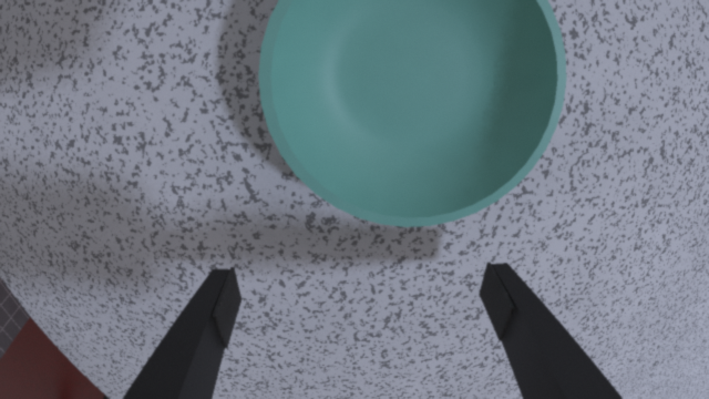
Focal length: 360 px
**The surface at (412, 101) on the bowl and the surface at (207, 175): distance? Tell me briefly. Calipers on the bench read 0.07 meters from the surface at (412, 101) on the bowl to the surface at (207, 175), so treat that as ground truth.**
I get 0.07 meters.

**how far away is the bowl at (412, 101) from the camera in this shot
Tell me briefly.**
It's 0.1 meters away.

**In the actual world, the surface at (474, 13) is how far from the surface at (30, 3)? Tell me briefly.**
0.152 meters

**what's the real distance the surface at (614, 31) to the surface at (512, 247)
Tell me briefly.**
Straight line: 0.091 meters.

